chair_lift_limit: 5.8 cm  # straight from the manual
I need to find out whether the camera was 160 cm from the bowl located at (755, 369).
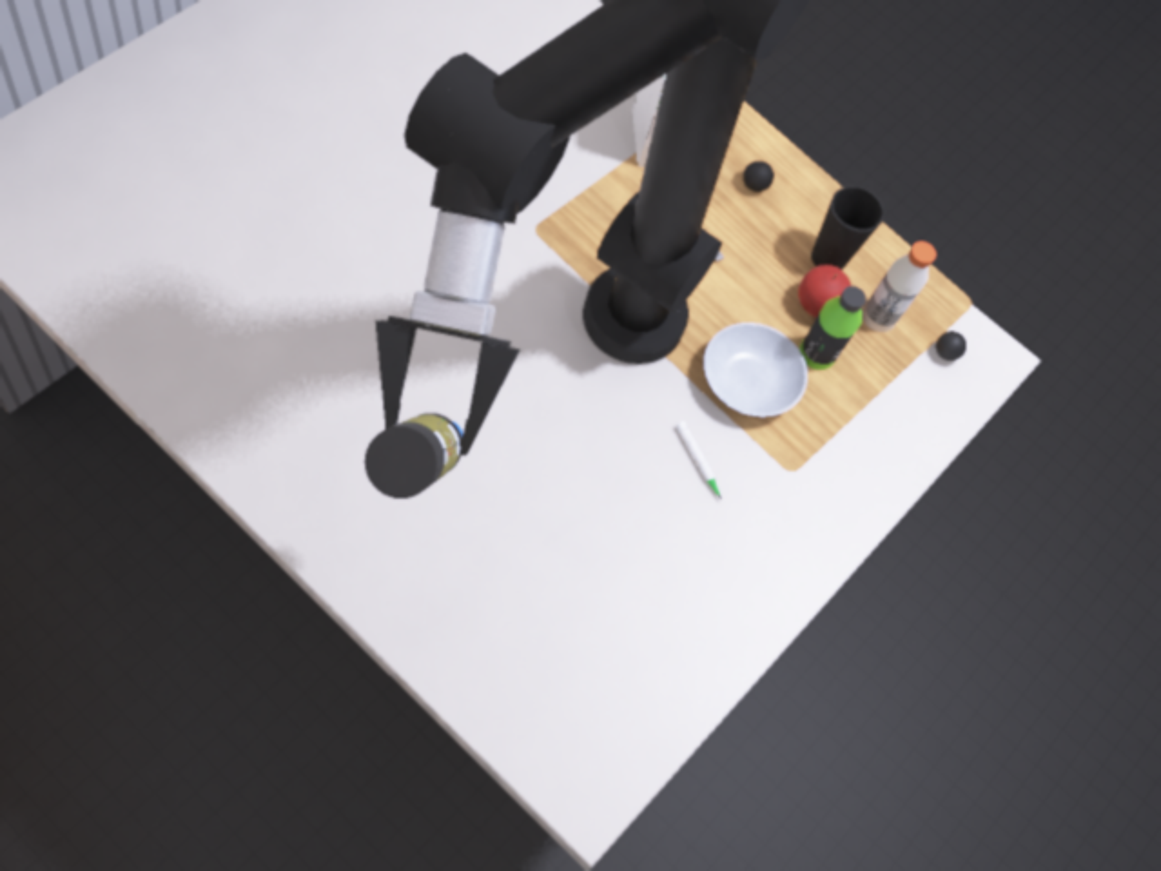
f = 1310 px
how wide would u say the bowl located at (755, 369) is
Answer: about 13 cm
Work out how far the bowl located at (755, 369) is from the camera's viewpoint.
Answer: about 165 cm
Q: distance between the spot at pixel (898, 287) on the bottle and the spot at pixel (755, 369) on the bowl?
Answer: about 20 cm
